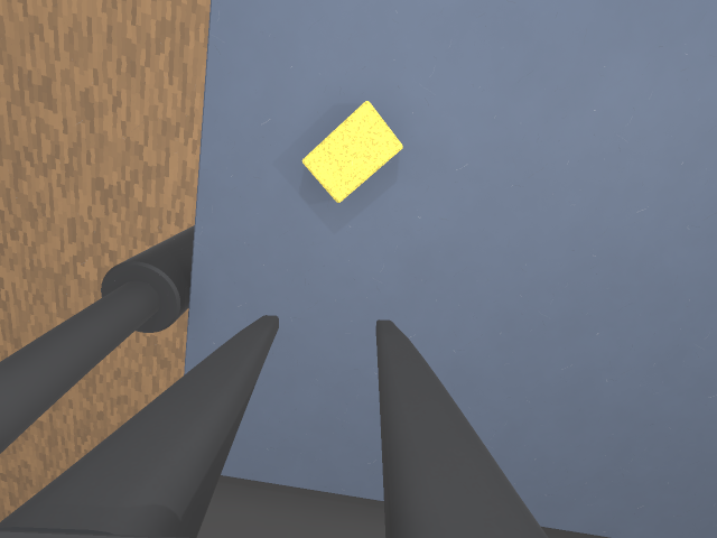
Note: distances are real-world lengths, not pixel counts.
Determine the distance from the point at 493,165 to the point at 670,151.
About 18.5 cm.
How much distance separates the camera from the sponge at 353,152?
About 35.3 cm.
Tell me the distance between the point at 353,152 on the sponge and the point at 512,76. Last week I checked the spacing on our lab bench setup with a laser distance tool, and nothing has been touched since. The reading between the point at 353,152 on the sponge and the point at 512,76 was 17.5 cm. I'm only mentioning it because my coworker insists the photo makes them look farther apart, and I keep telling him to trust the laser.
17.5 cm.
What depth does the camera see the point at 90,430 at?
About 130.1 cm.
